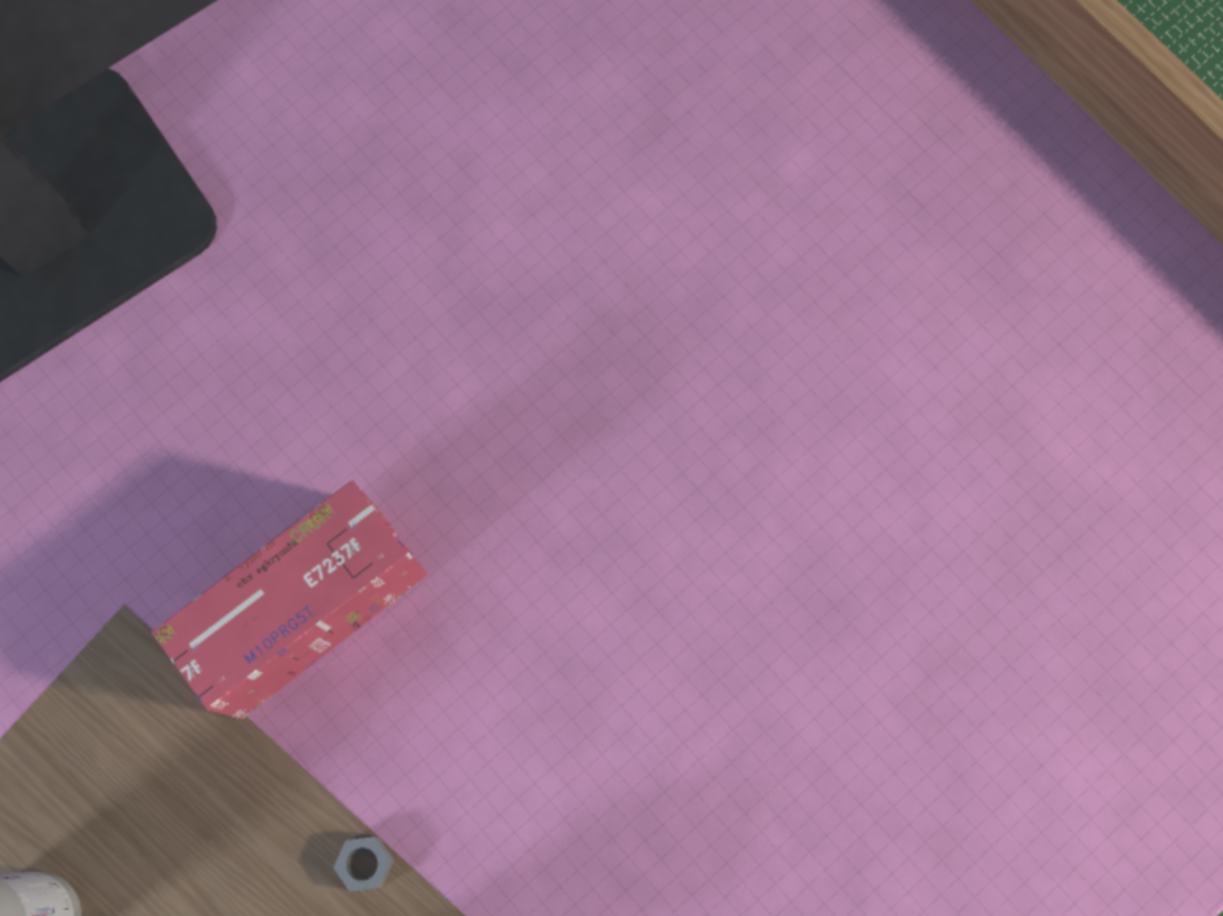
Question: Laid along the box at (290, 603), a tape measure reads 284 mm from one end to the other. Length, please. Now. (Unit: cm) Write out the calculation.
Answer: Real span ≈ 28.4 cm (your figure)
No estimate is needed, so the answer is 28.4 cm.
